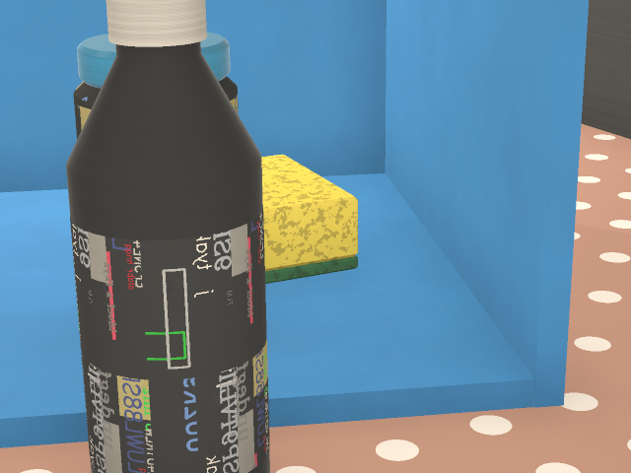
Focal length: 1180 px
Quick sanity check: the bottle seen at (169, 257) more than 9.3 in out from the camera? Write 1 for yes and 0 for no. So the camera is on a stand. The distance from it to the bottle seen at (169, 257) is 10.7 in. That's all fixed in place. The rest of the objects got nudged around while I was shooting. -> 1.
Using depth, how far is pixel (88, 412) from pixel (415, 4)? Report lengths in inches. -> Around 9.9 in.
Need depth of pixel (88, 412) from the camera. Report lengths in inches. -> Around 11.8 in.
